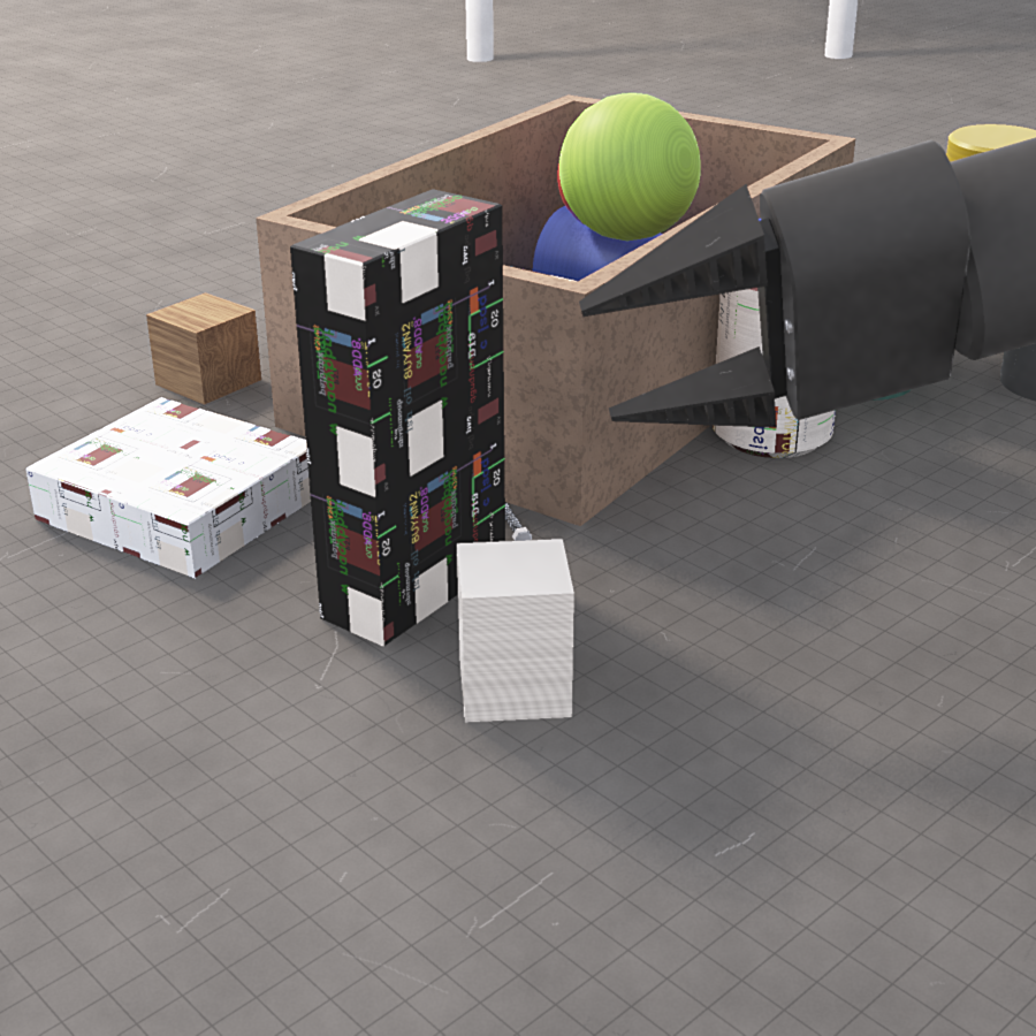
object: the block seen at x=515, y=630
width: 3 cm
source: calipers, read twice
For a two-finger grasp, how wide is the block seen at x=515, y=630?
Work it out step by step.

Real span ≈ 3.0 cm (given)
Answer: 3.0 cm
